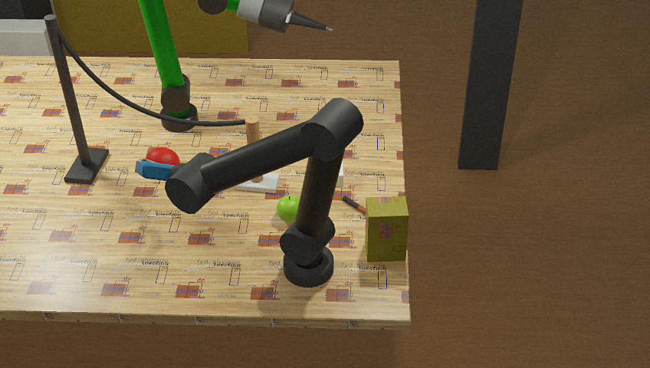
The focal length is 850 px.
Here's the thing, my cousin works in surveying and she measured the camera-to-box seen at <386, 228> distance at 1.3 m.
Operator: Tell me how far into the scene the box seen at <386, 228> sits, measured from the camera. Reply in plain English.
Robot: 1.3 m.
